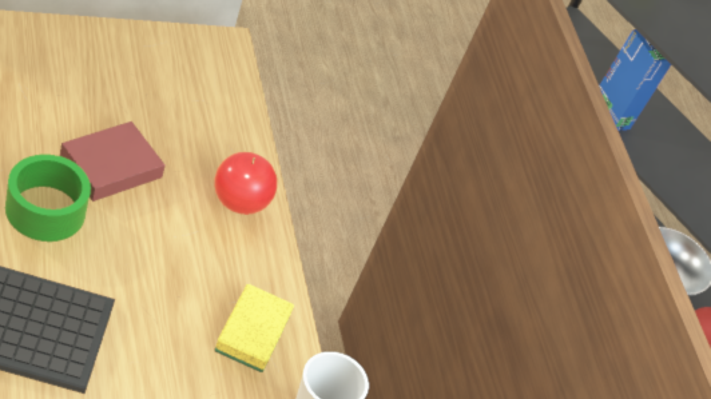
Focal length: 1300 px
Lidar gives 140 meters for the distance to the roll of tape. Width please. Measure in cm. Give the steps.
140 meters can't be right, so I'll go by the picture.
Depth ≈ 150.9 cm
Endpoints: (7, 193), (87, 203)
Span in pixels = √((87 - 7)² + (203 - 193)²) = 81 px
Actual span = depth · span in pixels / focal length = 150.9 · 81 / 1300 = 9.4 cm
